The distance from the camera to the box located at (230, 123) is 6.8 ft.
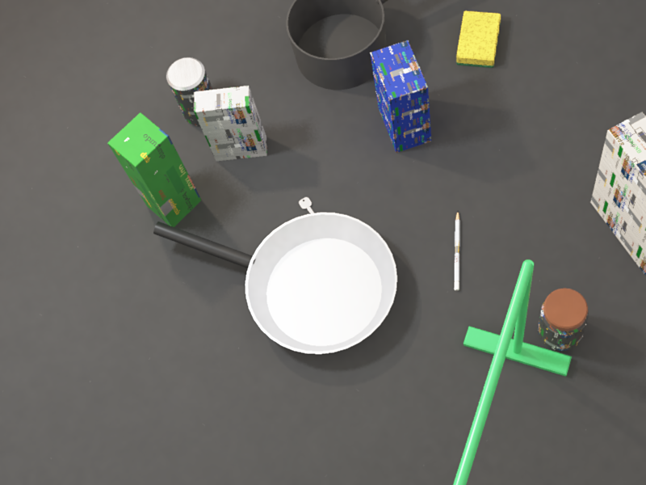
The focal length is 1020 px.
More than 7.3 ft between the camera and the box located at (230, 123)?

nope

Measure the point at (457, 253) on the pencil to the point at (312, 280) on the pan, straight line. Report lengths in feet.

1 ft

